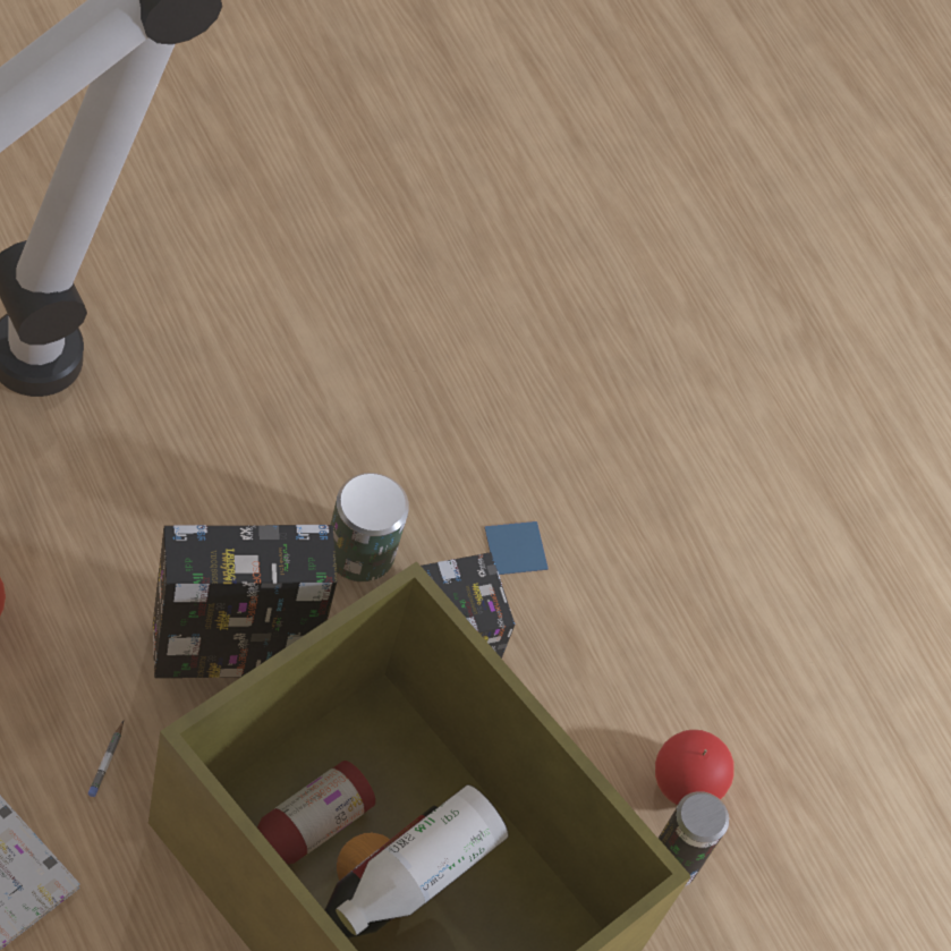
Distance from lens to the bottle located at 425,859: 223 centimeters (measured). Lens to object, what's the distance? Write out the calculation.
Depth ≈ 223.0 cm (given)
No estimate is needed, so the answer is 223.0 cm.
